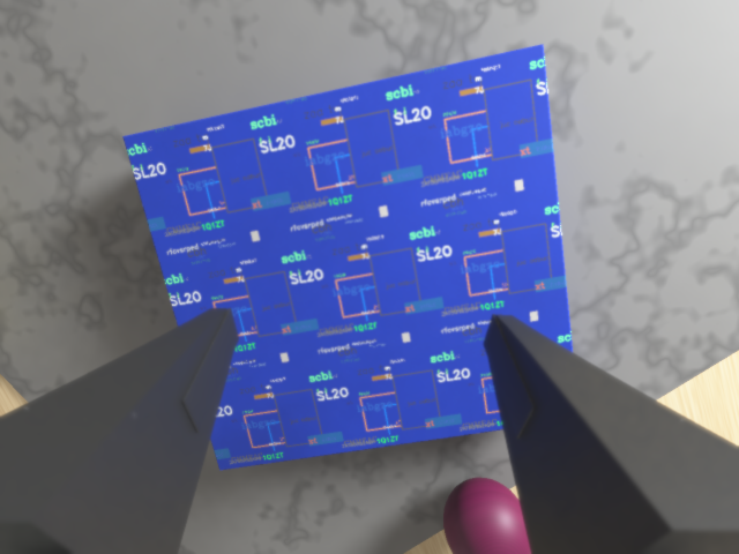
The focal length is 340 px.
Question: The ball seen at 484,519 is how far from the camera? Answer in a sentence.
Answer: The ball seen at 484,519 sits about 14.7 cm away.

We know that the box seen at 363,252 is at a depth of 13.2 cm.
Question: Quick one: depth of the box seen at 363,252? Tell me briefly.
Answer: 13.2 cm from the camera.

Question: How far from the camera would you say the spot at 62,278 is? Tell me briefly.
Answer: 16.9 cm.

